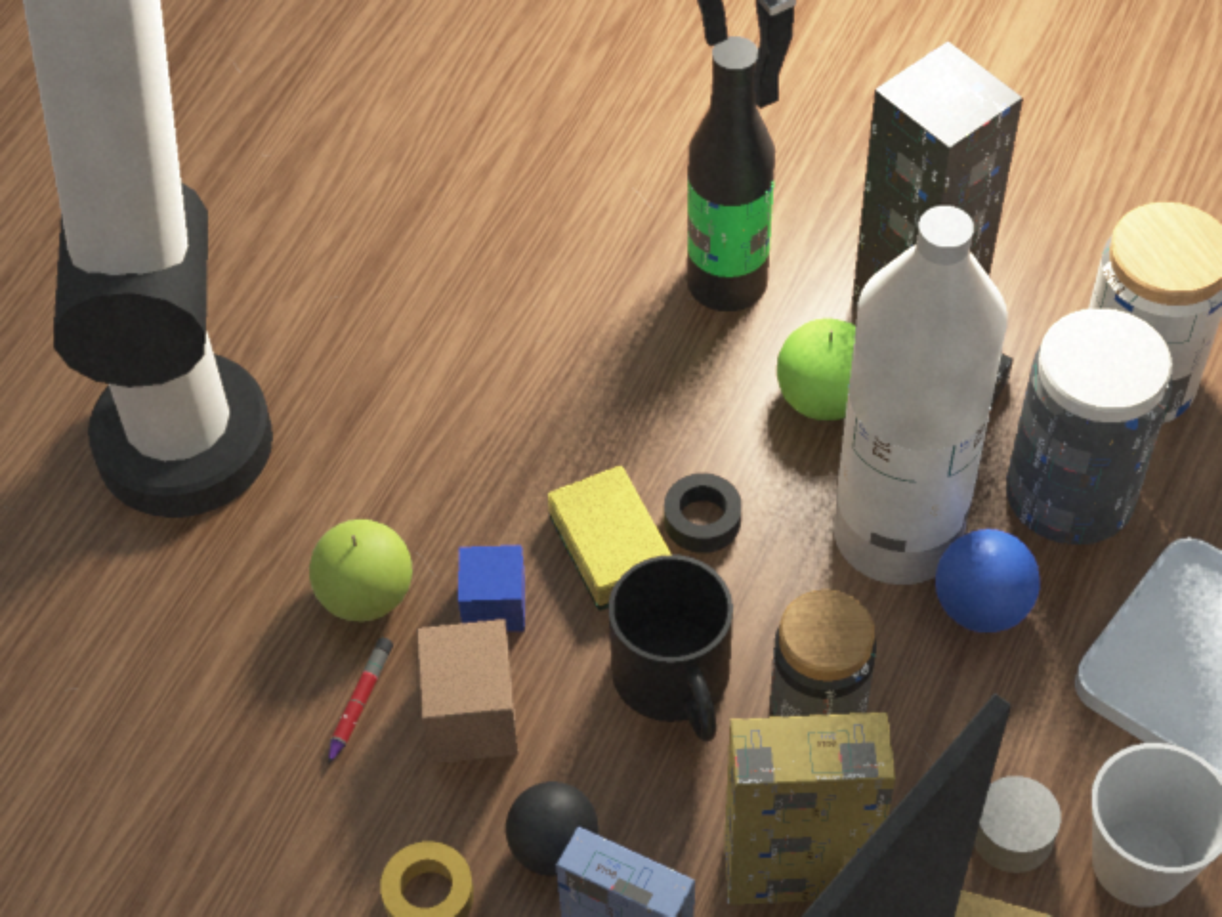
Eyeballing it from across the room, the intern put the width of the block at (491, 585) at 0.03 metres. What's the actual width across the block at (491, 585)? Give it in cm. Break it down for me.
Distance from the camera ≈ 141.0 cm
Edges: (459, 588), (524, 588)
Apparent size = 524 − 459 = 65 px
Focal length ≈ 2180 px
Real size = distance from the camera × apparent size ÷ focal length = 141.0 × 65 ÷ 2180 = 4.2 cm
